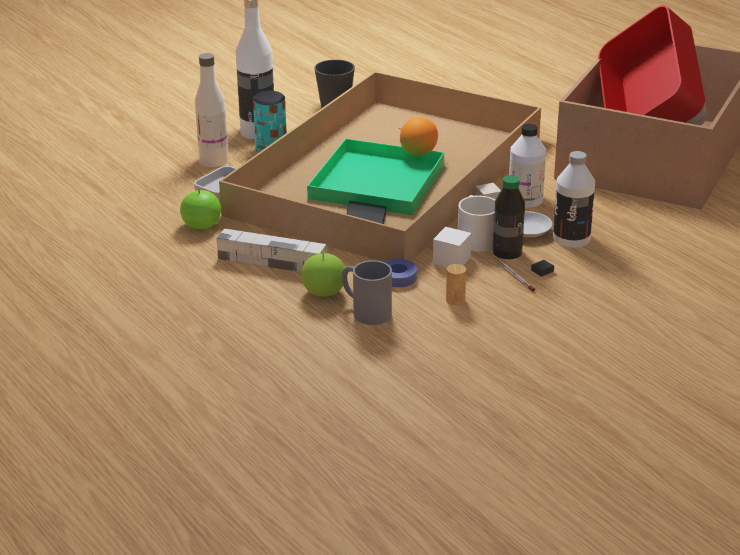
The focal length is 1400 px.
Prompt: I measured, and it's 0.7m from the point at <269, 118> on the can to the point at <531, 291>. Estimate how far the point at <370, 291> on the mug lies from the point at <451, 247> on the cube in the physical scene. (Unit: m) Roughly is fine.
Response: 0.2

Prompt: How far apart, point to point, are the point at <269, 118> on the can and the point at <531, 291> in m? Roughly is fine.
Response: 0.7

